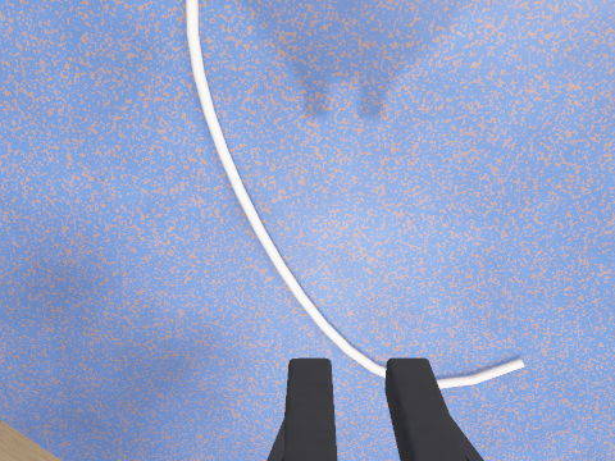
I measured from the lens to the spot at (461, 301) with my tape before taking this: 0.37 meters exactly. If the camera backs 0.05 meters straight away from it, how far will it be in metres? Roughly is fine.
0.42 meters

